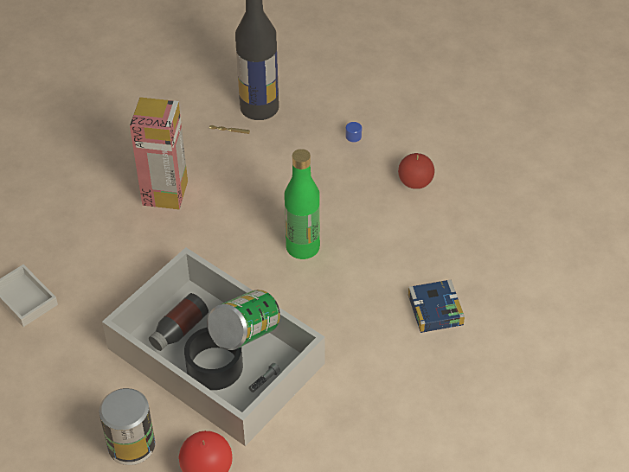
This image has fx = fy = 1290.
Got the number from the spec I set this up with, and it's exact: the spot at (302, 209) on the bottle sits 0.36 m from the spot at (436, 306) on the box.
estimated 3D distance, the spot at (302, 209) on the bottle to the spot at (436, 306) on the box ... 0.36 m
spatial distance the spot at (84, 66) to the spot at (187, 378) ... 1.1 m
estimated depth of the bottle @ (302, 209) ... 2.82 m
